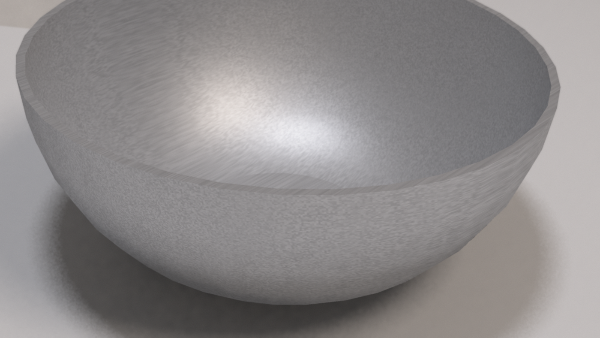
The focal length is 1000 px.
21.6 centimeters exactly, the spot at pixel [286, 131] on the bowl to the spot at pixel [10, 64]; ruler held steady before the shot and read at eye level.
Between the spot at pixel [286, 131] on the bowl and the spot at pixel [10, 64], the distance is 21.6 centimeters.
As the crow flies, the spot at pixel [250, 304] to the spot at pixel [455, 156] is 14 centimeters.
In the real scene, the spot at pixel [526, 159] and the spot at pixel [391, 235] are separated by 7.3 centimeters, point to point.
